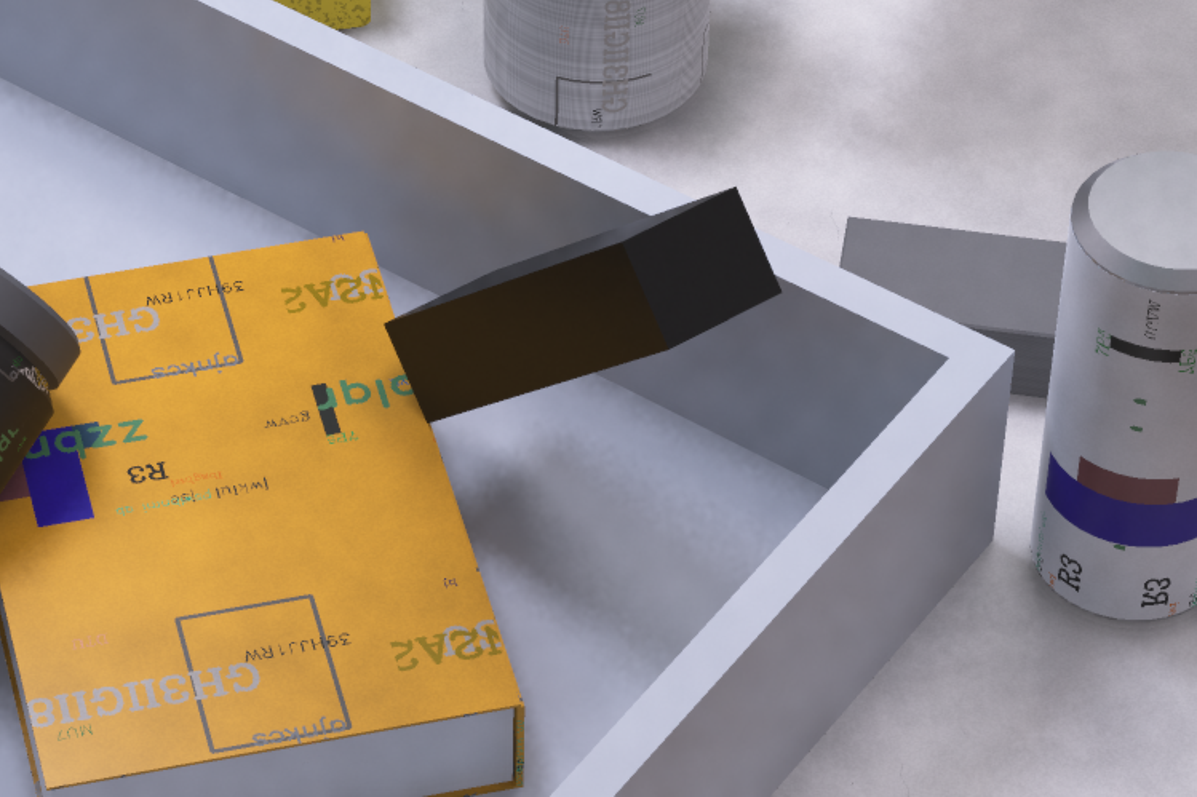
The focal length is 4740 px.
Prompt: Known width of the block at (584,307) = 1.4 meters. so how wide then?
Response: 1.4 meters can't be right. It looks like about 0.03 meters.

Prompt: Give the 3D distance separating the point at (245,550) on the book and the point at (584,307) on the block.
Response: 0.12 meters.

